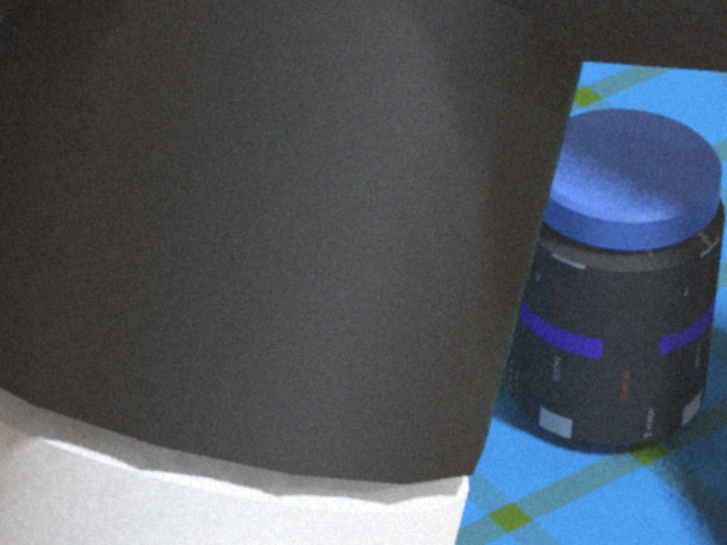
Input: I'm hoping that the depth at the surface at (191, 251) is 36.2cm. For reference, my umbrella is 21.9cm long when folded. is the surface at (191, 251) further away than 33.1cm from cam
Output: No.
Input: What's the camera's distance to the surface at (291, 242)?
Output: Roughly 26.4cm.
